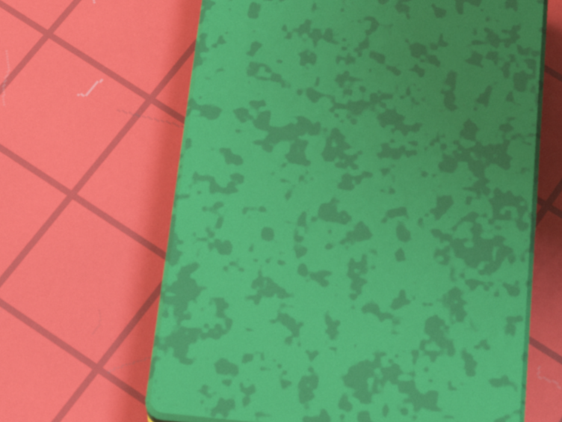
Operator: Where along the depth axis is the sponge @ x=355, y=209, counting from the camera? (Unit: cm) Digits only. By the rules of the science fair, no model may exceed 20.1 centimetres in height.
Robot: 35.9
